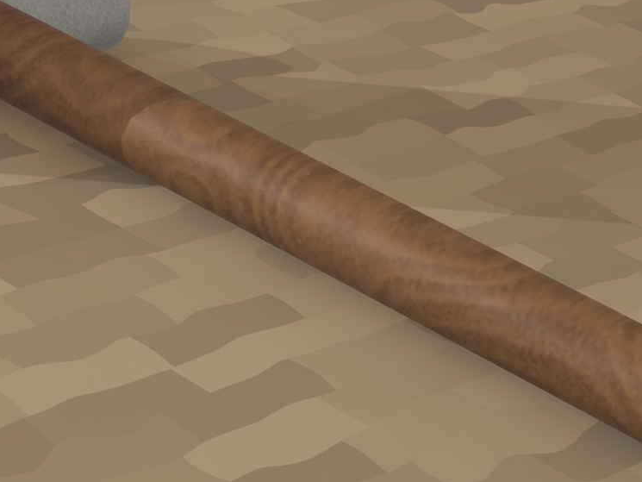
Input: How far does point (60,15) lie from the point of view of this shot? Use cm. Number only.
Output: 62
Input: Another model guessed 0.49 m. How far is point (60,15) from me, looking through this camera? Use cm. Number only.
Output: 62
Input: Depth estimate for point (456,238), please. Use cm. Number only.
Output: 52.1
